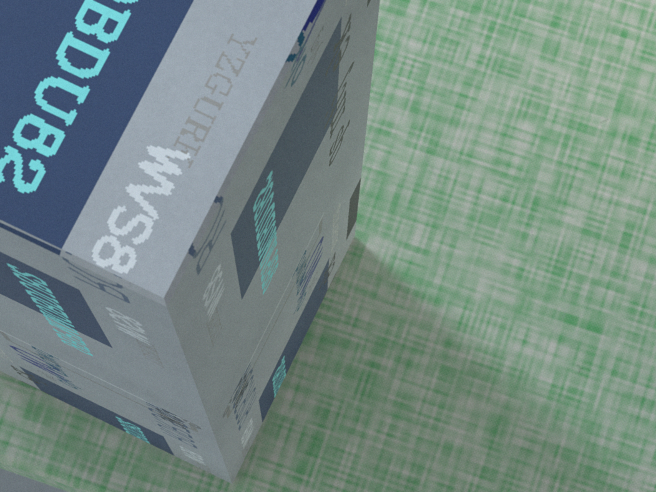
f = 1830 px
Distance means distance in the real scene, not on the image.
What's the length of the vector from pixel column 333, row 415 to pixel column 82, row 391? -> 0.078 m
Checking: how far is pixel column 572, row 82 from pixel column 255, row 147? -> 0.244 m
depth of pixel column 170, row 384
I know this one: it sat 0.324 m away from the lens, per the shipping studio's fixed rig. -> 0.324 m
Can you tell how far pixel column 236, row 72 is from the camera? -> 0.252 m
